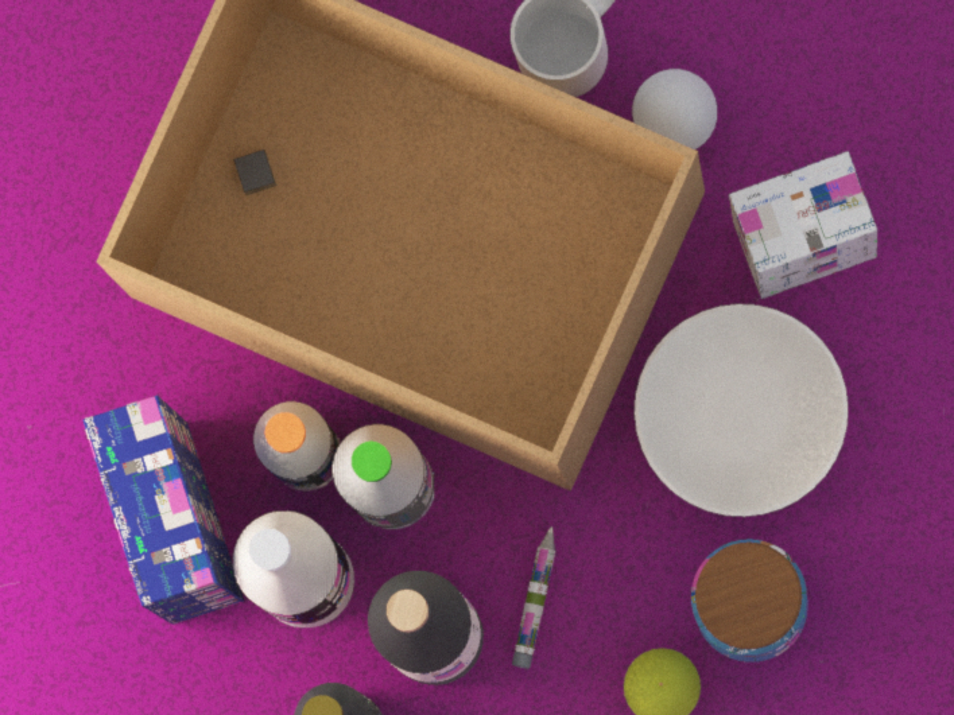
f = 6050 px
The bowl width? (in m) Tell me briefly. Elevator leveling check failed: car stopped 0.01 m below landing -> The span of the bowl from edge to edge is 0.17 m.
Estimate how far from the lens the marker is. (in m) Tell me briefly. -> Measured from the camera, the marker is 4.74 m away.
